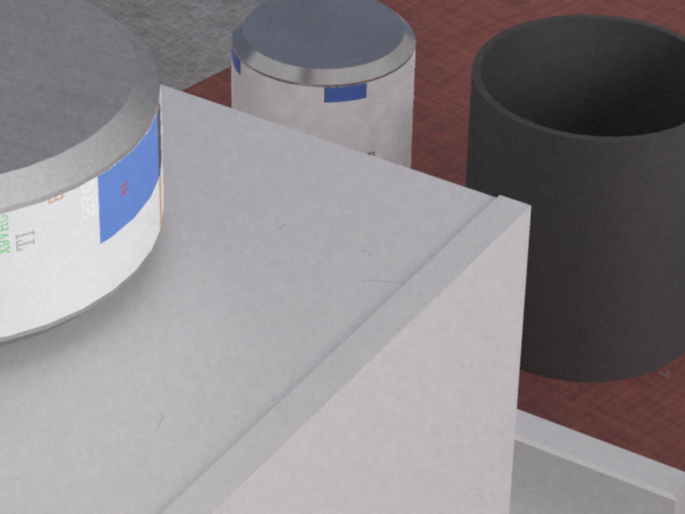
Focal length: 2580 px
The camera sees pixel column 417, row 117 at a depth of 43.8 in.
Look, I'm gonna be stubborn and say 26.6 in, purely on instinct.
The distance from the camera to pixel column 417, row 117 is 43.8 in.
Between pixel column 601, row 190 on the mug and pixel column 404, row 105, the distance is 3 in.
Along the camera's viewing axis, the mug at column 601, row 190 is 35.8 in out.
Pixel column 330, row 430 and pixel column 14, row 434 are 2.1 in apart.
